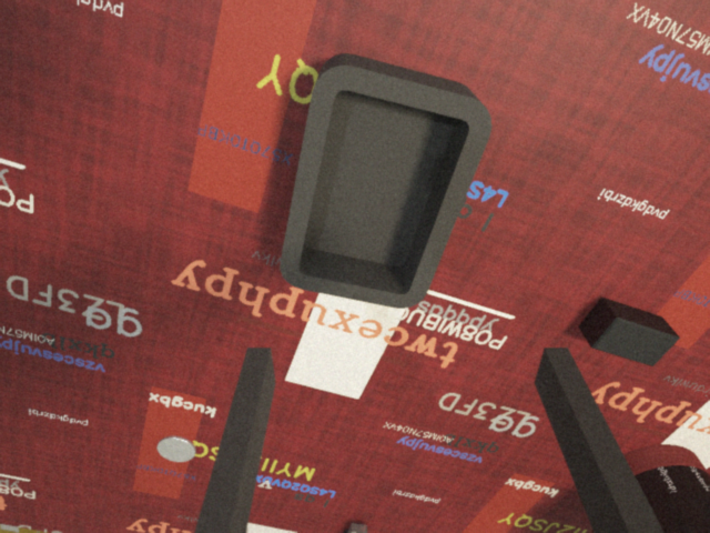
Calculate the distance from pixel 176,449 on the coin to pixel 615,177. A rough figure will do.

Approximately 29 cm.

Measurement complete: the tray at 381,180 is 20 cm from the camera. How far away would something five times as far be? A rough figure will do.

That would be 100 cm.

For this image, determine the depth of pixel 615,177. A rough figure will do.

That's 20 cm.

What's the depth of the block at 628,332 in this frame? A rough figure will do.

22 cm.

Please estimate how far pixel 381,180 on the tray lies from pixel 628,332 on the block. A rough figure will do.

Straight line: 14 cm.

